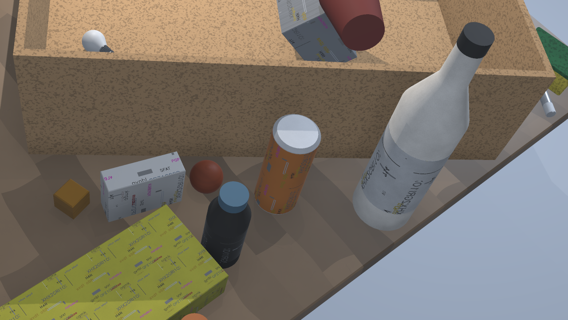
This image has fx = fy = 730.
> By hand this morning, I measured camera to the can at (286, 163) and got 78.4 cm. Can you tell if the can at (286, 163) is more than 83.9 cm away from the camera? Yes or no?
no
